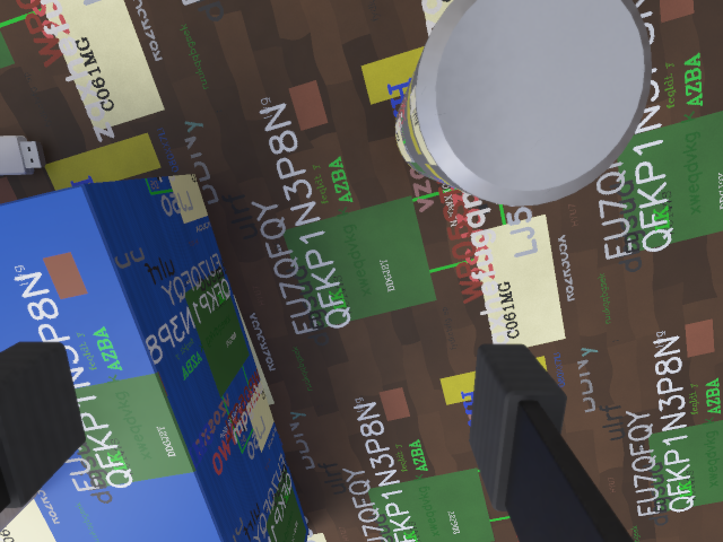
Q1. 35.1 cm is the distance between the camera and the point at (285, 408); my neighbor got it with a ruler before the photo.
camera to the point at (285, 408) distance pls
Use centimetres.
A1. 35.1 cm

